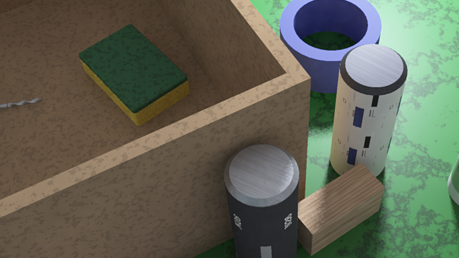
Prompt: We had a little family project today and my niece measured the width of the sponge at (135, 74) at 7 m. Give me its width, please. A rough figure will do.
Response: That 7 m doesn't fit this picture. I'd estimate 7 cm.

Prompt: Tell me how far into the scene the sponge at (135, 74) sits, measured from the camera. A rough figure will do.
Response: ~61 cm

